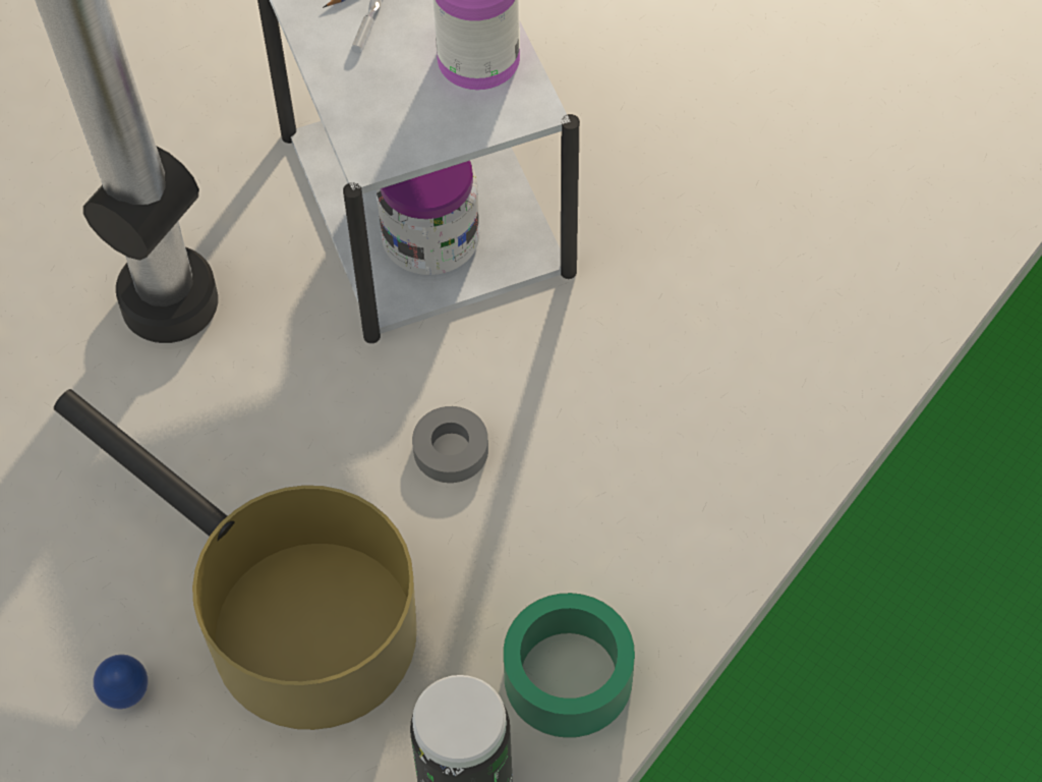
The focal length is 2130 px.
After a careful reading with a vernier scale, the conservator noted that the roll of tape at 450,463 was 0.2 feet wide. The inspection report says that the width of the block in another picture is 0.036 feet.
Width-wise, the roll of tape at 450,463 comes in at 0.2 feet.
